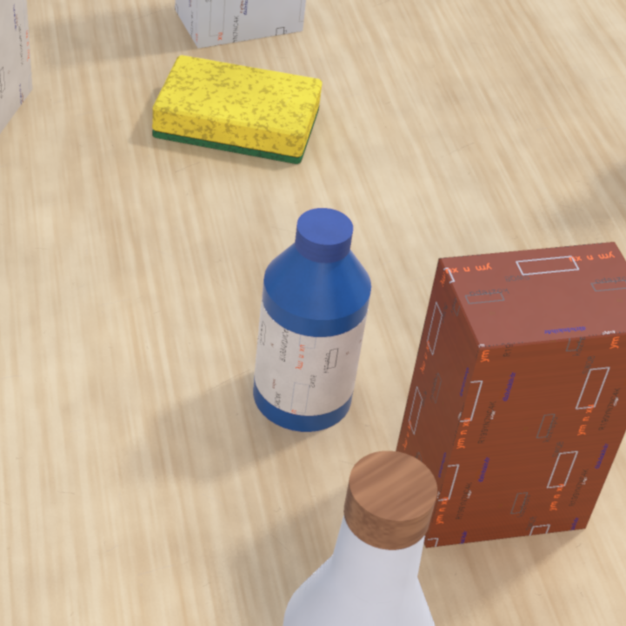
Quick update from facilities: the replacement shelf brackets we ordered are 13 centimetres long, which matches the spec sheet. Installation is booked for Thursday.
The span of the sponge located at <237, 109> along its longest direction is 11.5 centimetres.
